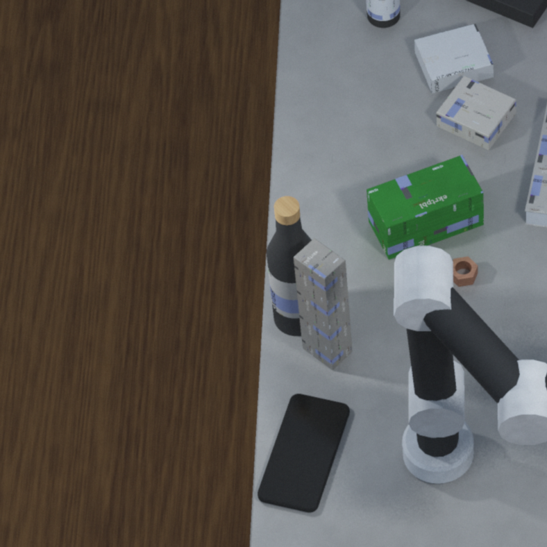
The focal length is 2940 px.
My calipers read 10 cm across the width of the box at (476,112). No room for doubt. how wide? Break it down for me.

Actual size = 10.0 cm, as given
No estimate is needed, so the answer is 10.0 cm.
